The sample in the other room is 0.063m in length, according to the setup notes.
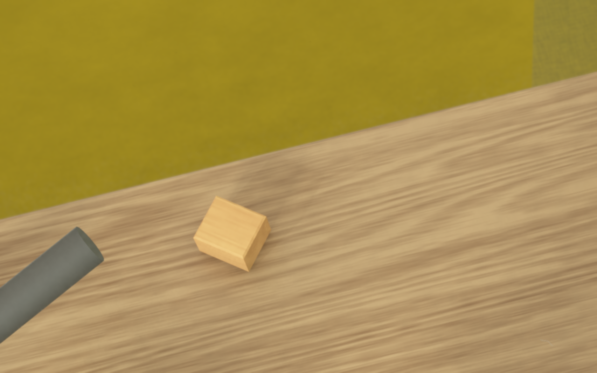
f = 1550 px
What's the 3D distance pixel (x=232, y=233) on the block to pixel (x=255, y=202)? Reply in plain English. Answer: The segment joining pixel (x=232, y=233) on the block and pixel (x=255, y=202) has a length of 0.035m.
